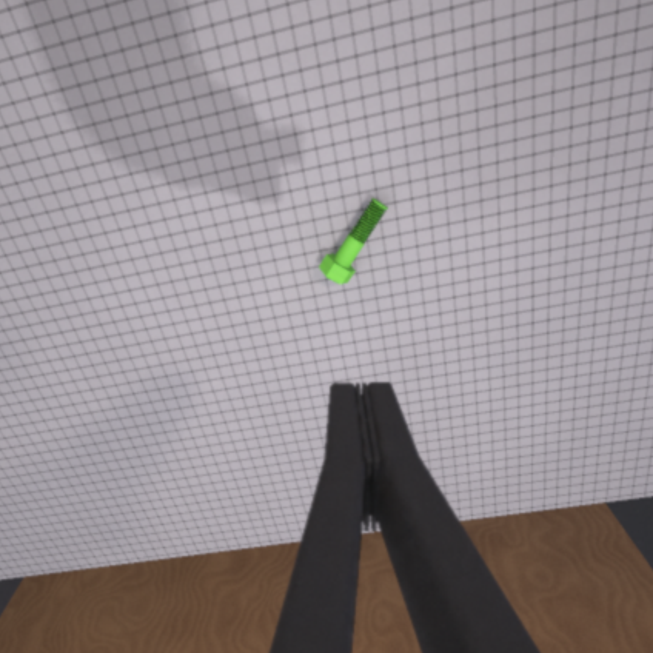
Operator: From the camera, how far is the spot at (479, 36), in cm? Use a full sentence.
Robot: The distance from the camera to the spot at (479, 36) is 23.5 cm.
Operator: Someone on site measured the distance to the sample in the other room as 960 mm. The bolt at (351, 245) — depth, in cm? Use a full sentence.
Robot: In camera coordinates, the bolt at (351, 245) has a depth of 26.9 cm.
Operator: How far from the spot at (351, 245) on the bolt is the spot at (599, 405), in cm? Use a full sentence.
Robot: The segment joining the spot at (351, 245) on the bolt and the spot at (599, 405) has a length of 23.1 cm.
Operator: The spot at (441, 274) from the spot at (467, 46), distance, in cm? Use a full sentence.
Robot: The vector from the spot at (441, 274) to the spot at (467, 46) has a length of 12.7 cm.
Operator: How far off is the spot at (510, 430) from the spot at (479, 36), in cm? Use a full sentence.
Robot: Between the spot at (479, 36) and the spot at (510, 430), the distance is 26.9 cm.
